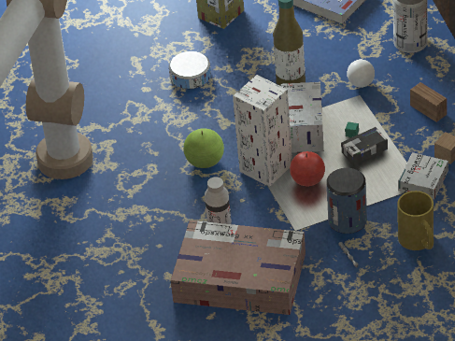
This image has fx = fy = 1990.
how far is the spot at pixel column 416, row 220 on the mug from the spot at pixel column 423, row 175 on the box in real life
18 centimetres
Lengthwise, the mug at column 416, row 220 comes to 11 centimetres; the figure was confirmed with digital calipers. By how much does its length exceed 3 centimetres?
8 centimetres
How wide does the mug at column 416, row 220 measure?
6 centimetres
